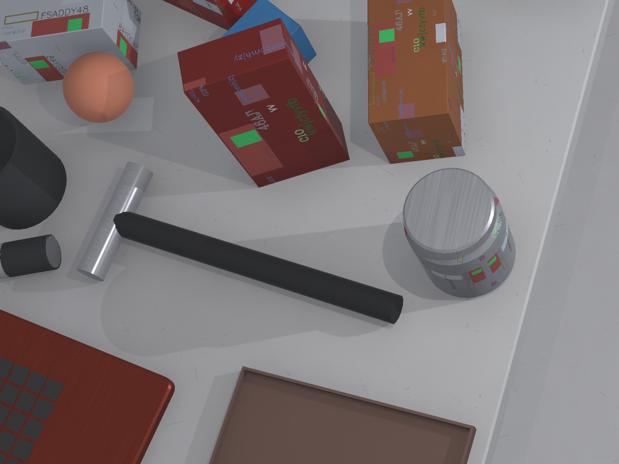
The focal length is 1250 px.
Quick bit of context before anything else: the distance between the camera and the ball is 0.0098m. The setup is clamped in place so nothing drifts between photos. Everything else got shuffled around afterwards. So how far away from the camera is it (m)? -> About 1.15m, going by the photo. Is 0.0098m a typo?
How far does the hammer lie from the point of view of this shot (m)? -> Roughly 1.09m.
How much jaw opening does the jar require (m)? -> Roughly 0.07m.
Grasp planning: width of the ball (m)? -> Roughly 0.07m.
